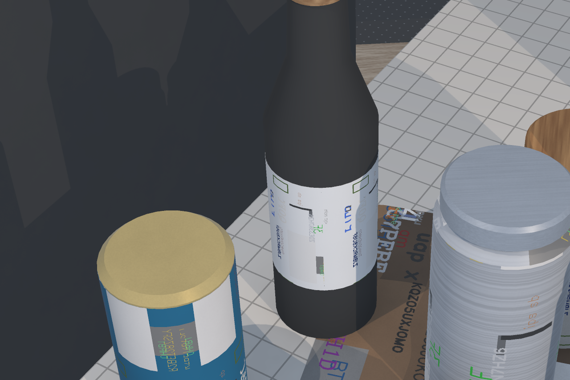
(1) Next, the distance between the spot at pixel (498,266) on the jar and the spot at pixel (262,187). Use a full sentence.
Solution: The segment joining the spot at pixel (498,266) on the jar and the spot at pixel (262,187) has a length of 75.8 centimetres.
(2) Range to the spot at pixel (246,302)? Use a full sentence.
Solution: Measured from the camera, the spot at pixel (246,302) is 69.7 centimetres away.
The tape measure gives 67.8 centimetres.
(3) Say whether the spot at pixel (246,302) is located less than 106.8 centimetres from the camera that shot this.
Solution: yes
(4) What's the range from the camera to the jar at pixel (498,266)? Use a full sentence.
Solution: In camera coordinates, the jar at pixel (498,266) has a depth of 51.8 centimetres.
